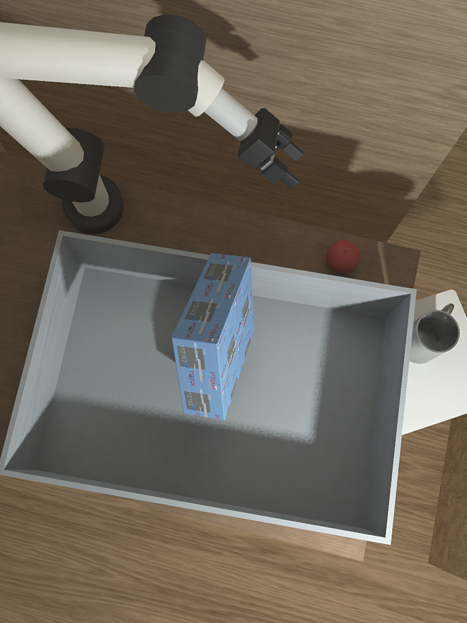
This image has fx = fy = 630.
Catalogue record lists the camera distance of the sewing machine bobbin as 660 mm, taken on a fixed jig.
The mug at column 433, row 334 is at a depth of 1180 mm.
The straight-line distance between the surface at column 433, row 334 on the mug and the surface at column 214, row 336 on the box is 527 mm.
